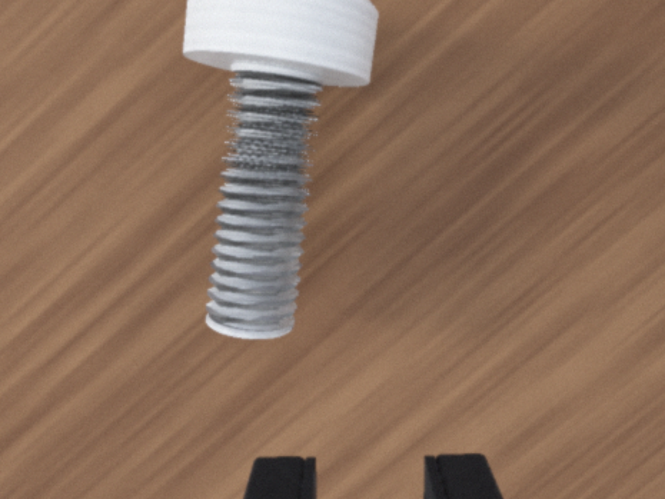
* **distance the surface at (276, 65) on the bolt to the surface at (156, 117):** 4.3cm.
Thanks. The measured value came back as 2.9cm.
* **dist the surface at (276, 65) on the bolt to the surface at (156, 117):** 2.9cm.
